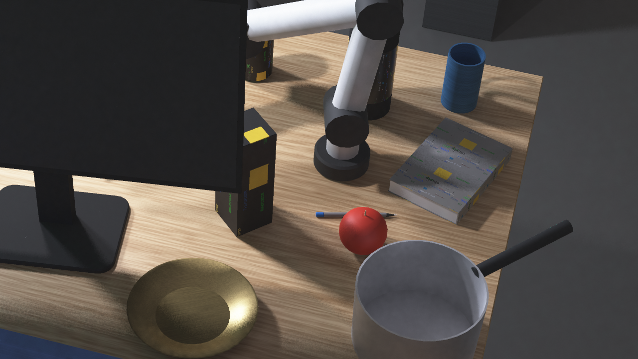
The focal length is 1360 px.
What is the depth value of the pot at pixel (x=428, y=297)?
Relative to the camera, the pot at pixel (x=428, y=297) sits at a depth of 7.1 ft.
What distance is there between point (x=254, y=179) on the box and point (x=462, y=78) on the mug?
The vector from point (x=254, y=179) on the box to point (x=462, y=78) on the mug has a length of 1.6 ft.
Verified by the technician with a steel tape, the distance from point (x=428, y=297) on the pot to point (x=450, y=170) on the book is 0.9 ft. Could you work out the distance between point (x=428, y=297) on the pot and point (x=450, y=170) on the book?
Measured in 3D, the distance from point (x=428, y=297) on the pot to point (x=450, y=170) on the book is 0.9 ft.
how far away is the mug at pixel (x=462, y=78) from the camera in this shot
The camera depth at the mug at pixel (x=462, y=78) is 8 ft.
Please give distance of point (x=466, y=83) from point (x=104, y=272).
Point (x=466, y=83) and point (x=104, y=272) are 2.4 ft apart.
